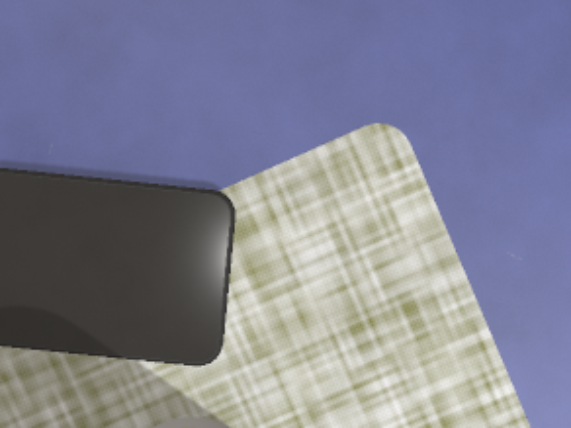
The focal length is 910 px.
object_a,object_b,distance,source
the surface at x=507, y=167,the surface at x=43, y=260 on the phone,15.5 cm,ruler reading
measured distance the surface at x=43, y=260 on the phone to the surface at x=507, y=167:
15.5 cm.
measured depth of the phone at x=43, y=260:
29.8 cm.
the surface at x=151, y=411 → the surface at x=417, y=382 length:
9.1 cm.
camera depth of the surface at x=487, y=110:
30 cm.
